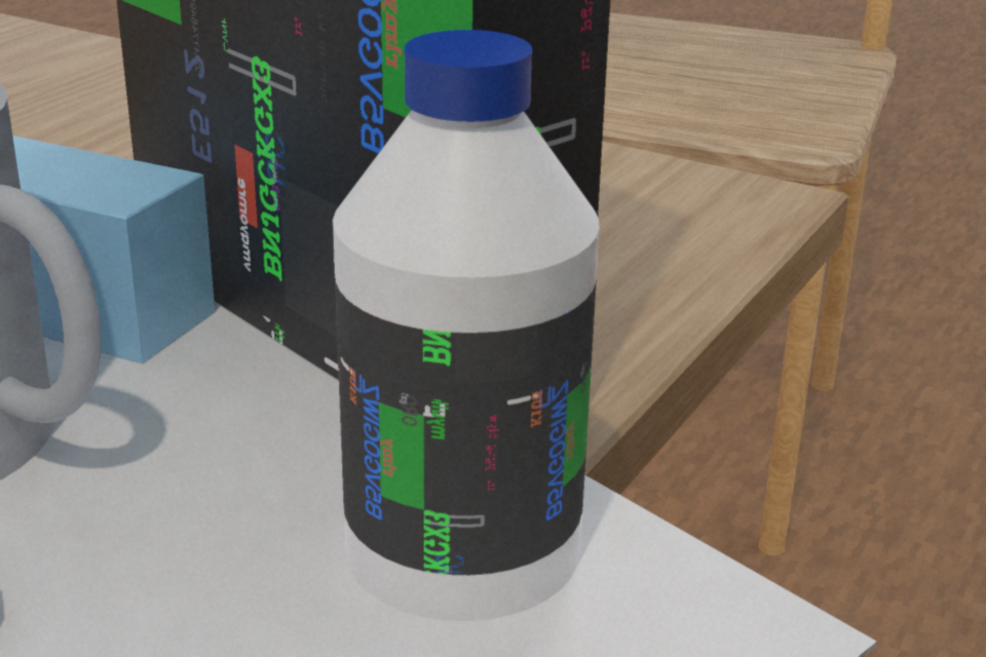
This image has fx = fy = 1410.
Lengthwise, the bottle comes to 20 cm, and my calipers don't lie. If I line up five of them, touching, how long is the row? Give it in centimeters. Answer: 100 cm.
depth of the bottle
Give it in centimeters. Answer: 44 cm.
